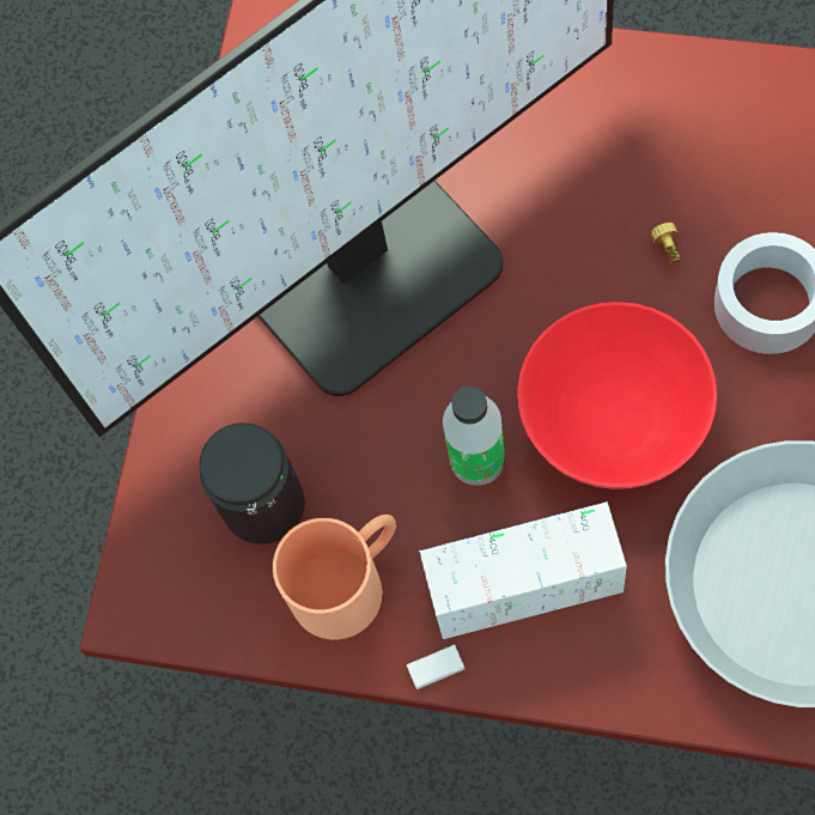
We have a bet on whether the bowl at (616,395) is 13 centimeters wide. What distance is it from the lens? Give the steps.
True size ≈ 17.4 cm
Opposite edges: (549, 462), (684, 327)
Size in the image = √((684 - 549)² + (462 - 327)²) = 191 px
Focal length ≈ 1760 px
Distance = focal length · true size / size in the image = 1760 · 17.4 / 191 = 160.3 cm
